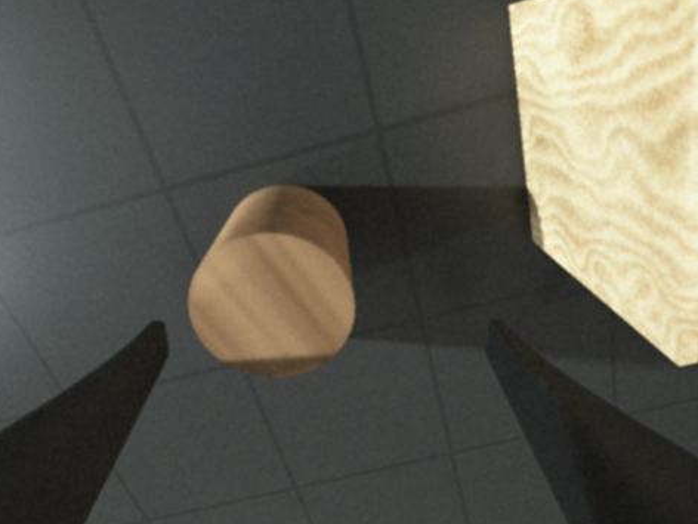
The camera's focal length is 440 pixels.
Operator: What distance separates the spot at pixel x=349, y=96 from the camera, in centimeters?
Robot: About 9.1 centimetres.
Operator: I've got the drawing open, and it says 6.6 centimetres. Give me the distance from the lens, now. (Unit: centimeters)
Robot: No need to estimate: it's 6.6 centimetres.
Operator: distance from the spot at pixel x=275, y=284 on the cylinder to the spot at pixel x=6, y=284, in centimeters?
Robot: 5.5 centimetres
